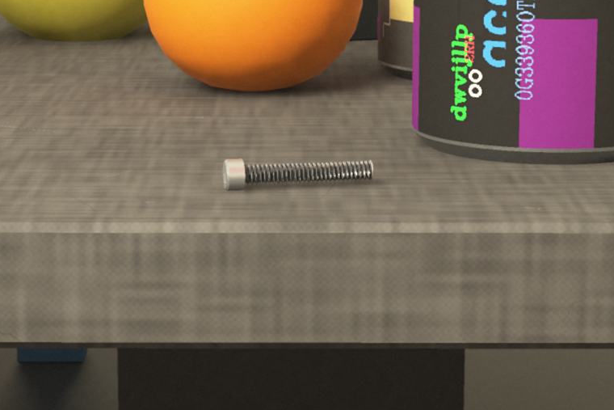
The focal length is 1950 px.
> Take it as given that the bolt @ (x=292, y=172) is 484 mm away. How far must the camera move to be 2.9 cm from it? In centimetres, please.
45.5
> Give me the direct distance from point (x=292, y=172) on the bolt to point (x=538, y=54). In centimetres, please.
7.6
